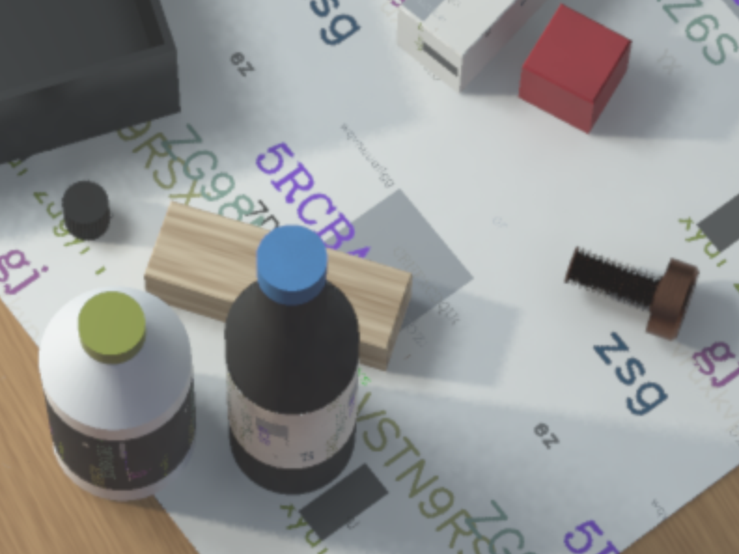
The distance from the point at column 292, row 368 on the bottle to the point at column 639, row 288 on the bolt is 23 centimetres.
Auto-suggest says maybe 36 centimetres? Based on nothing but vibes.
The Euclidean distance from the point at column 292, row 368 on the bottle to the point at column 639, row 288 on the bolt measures 23 centimetres.
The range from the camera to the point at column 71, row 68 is 202 centimetres.
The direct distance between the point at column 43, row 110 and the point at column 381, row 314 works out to 19 centimetres.
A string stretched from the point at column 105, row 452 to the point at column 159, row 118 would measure 21 centimetres.
